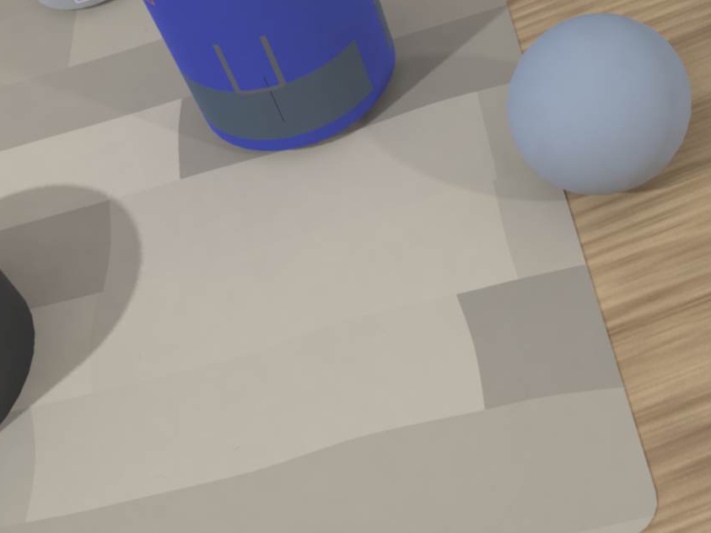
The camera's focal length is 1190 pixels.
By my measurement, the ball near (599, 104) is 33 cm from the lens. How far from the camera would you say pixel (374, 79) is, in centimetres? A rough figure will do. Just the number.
41
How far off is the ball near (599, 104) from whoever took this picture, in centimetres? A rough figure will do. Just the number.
33
